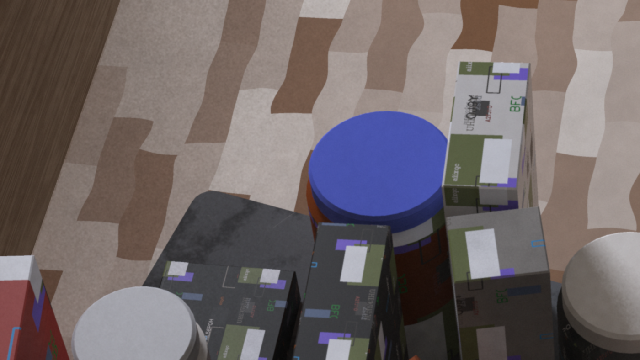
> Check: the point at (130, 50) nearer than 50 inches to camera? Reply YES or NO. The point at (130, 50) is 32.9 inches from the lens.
YES
